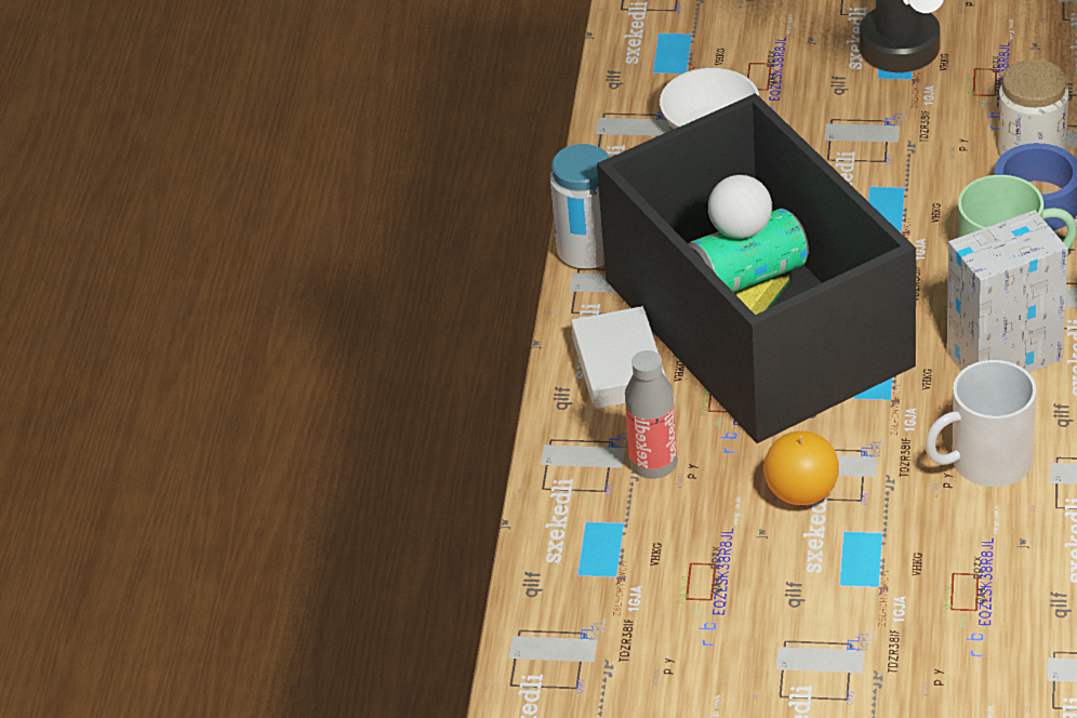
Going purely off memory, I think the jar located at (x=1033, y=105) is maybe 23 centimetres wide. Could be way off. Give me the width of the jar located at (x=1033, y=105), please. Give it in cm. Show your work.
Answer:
Depth ≈ 377.5 cm
Edges: (999, 107), (1067, 107)
Size in pixels = 1067 - 999 = 68 px
Focal length ≈ 3430 px
Physical size = depth · size in pixels / focal length = 377.5 · 68 / 3430 = 7.5 cm
